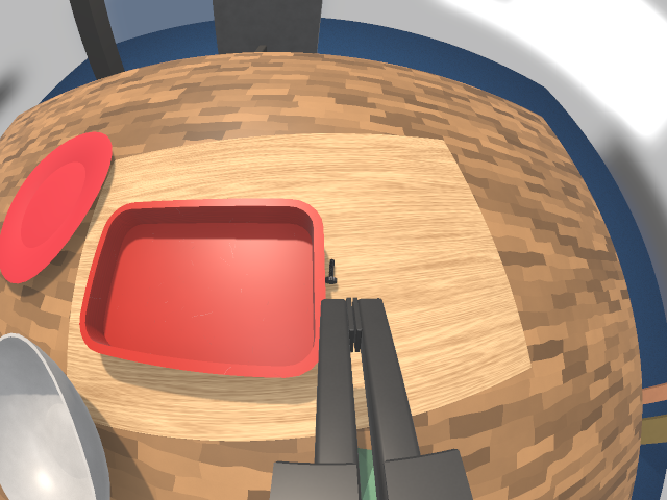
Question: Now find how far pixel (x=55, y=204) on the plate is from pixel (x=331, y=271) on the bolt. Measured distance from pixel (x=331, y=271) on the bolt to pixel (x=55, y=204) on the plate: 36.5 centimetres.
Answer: 36.5 centimetres

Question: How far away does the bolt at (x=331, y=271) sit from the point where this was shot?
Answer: Around 20.5 centimetres

